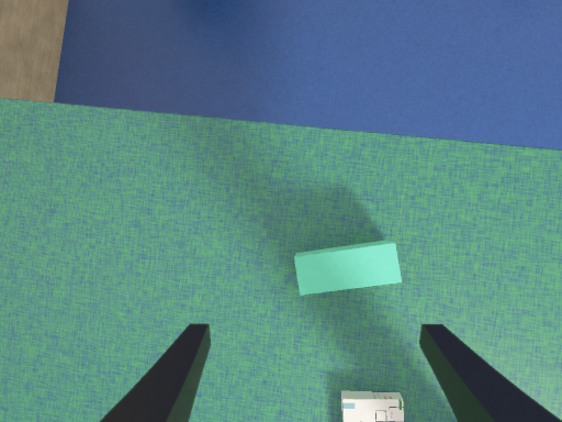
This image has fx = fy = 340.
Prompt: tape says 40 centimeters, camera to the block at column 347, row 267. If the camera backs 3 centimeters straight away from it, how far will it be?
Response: 43 centimeters

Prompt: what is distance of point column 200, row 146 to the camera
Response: 48.7 centimeters

